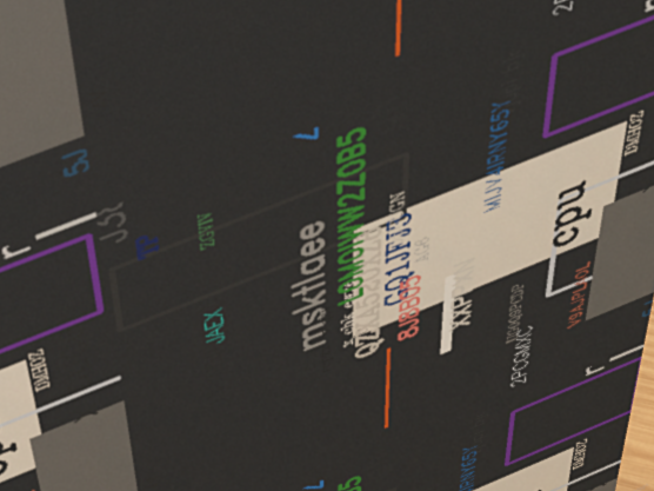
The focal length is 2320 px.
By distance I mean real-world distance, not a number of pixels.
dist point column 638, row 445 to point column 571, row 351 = 153 millimetres
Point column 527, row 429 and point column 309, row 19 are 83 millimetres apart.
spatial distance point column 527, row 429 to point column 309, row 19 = 83 millimetres
